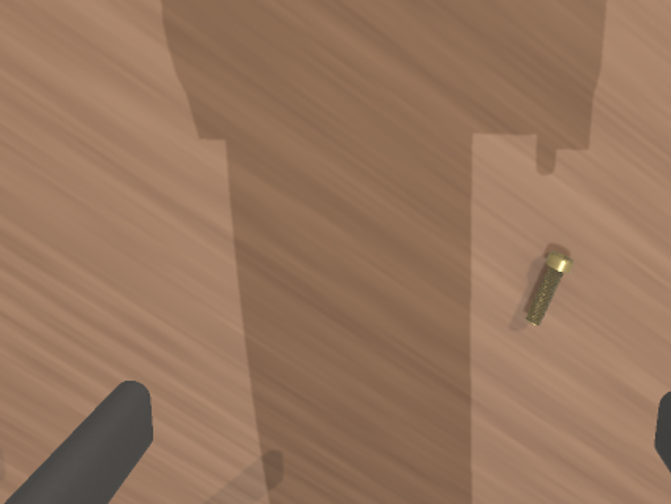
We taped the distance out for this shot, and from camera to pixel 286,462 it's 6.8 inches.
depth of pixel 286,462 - 6.8 inches.
